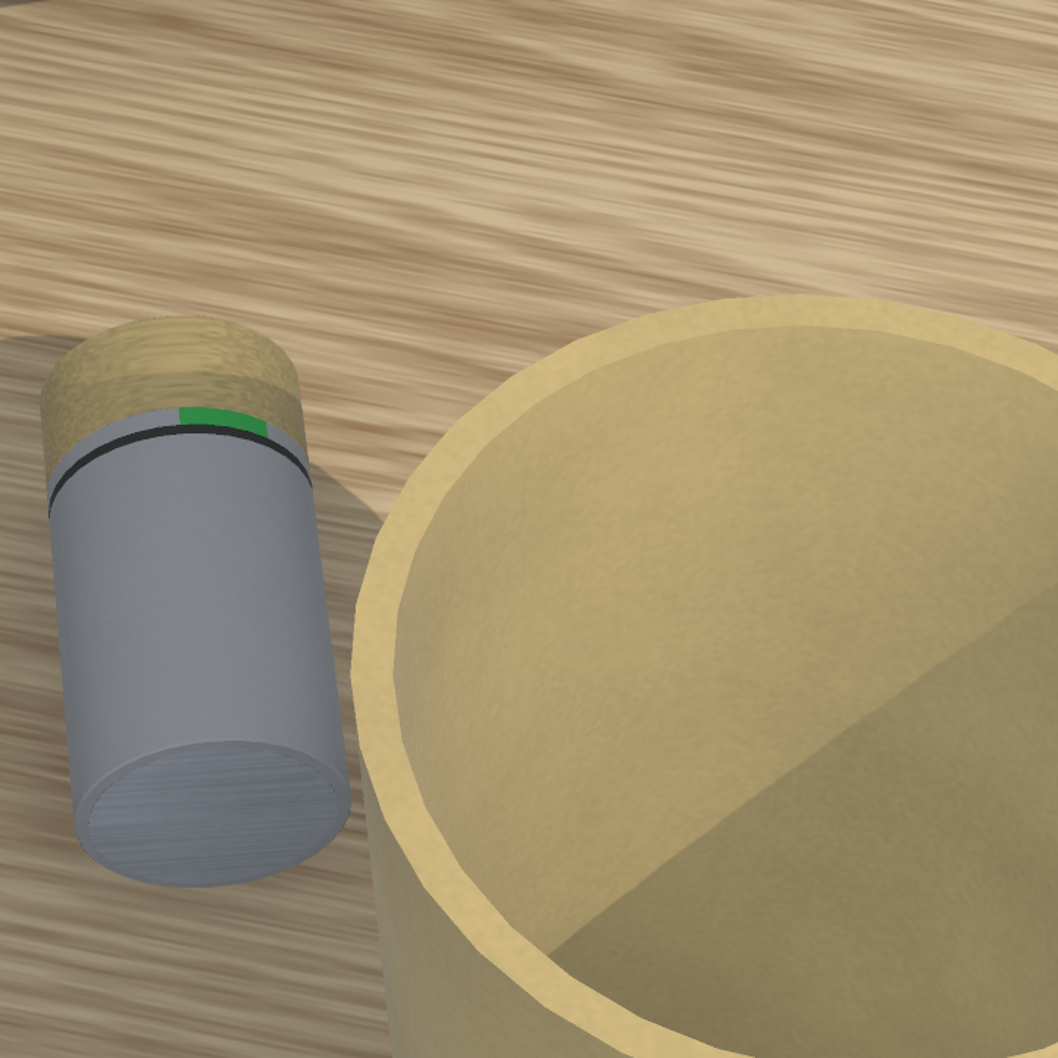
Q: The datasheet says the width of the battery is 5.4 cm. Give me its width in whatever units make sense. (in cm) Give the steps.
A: Actual size = 5.4 cm (given)
So the width is 5.4 cm.
